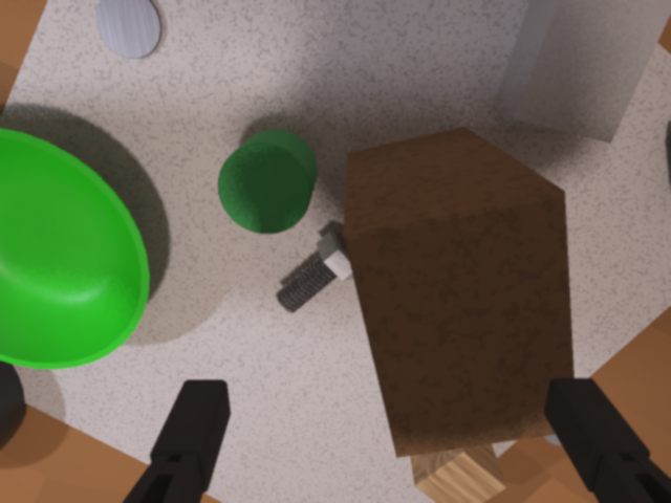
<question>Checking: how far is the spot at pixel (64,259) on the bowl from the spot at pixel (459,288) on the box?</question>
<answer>17.4 cm</answer>
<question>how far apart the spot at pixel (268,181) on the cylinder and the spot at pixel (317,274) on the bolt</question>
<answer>4.8 cm</answer>
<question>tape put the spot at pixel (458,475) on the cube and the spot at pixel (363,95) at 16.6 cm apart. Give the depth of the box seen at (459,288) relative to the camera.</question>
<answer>10.3 cm</answer>
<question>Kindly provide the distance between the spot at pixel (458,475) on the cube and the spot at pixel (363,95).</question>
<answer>16.6 cm</answer>
